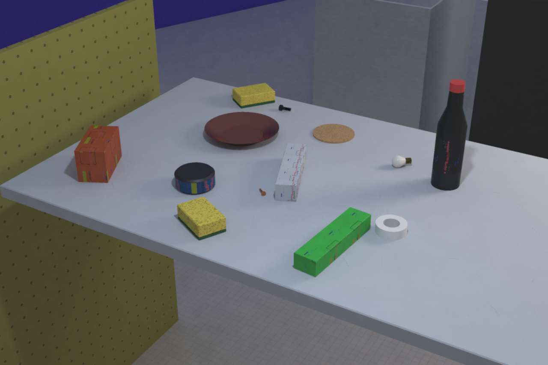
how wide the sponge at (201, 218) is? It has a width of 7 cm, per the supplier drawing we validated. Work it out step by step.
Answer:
True size = 7.0 cm (given)
So the width is 7.0 cm.
